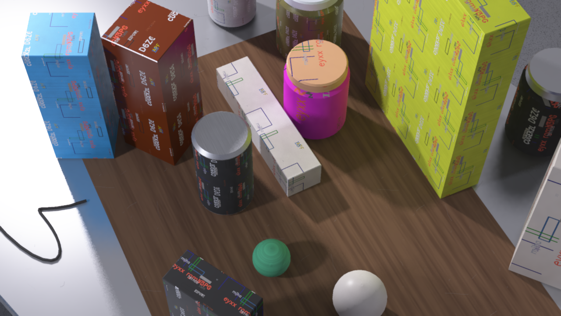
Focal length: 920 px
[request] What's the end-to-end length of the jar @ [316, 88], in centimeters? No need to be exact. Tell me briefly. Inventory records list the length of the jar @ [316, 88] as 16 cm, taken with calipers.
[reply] 16 cm.
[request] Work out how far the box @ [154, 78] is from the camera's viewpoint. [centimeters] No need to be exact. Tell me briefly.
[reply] It's 129 cm away.
